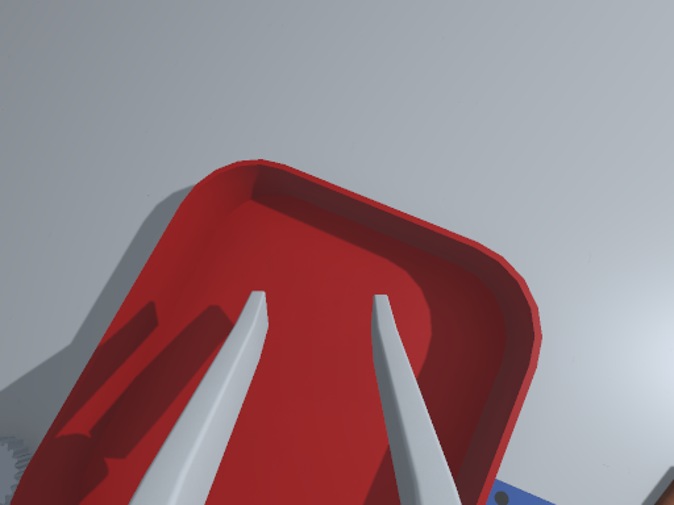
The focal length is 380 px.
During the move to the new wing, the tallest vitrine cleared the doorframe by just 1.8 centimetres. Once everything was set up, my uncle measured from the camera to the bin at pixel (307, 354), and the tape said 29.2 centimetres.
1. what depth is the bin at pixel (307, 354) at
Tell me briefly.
From what you told me, 29.2 centimetres.
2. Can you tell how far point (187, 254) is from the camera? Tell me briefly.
The depth is 30.2 centimetres.
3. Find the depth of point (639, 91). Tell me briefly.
31.2 centimetres from the camera.
